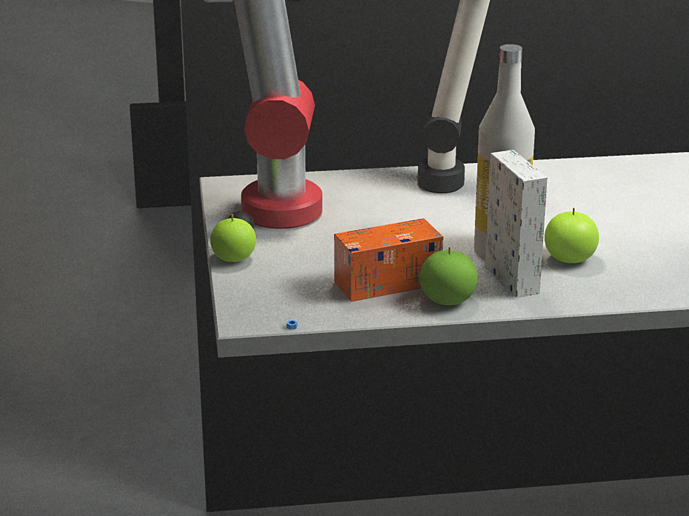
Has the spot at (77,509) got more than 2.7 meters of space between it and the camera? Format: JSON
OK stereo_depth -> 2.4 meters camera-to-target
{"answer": false}
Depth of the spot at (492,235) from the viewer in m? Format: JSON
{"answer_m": 1.6}
